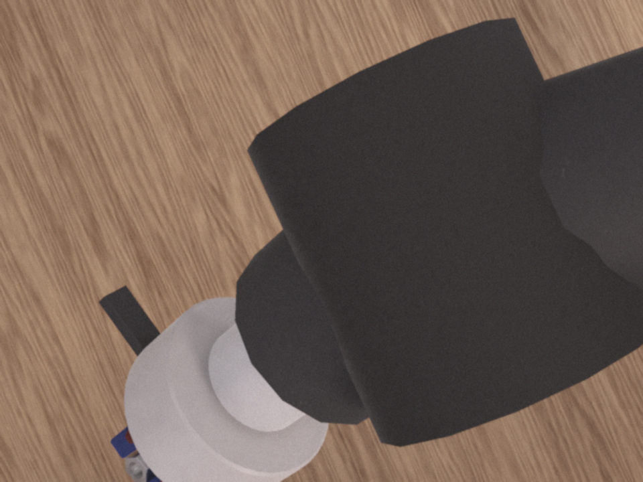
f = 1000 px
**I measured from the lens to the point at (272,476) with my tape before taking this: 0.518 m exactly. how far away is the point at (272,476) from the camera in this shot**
0.518 m

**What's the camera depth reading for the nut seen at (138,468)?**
0.628 m

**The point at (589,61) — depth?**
1.116 m

